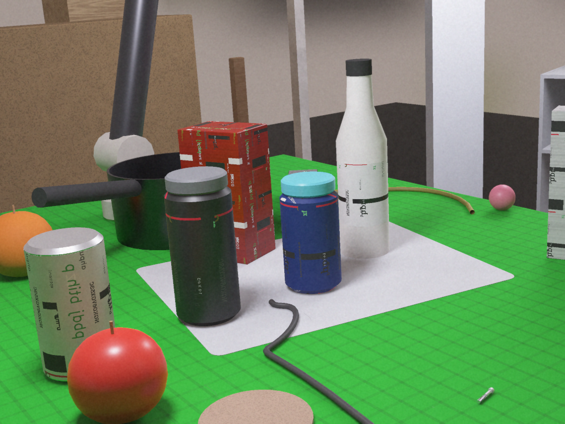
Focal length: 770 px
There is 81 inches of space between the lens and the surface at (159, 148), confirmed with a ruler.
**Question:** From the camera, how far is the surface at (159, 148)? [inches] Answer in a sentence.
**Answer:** It's 81 inches away.

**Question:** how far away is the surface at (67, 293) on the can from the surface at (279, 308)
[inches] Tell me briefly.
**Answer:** 7.1 inches

